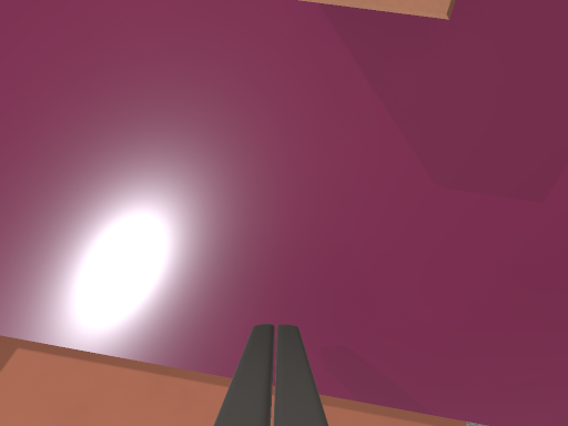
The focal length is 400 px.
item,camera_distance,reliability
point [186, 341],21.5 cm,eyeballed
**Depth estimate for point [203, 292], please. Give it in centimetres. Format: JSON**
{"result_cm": 14.5}

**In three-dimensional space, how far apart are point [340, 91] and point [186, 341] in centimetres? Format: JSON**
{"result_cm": 12.4}

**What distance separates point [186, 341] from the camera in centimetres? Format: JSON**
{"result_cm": 16.9}

